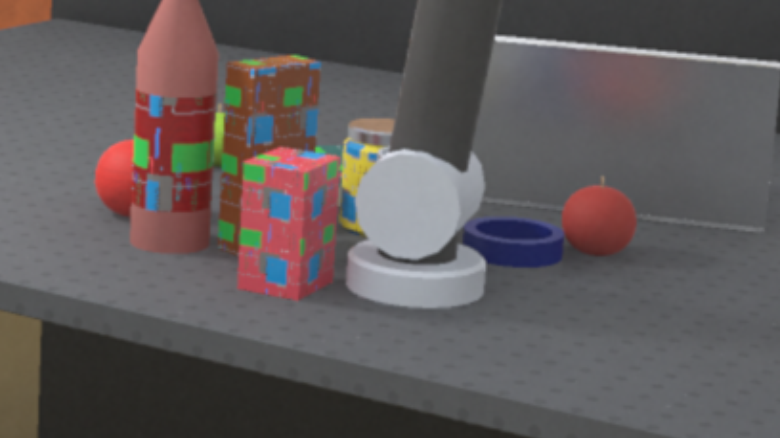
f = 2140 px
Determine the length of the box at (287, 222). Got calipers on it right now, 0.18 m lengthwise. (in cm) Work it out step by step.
Real size = 18.0 cm (your figure)
Answer: 18.0 cm
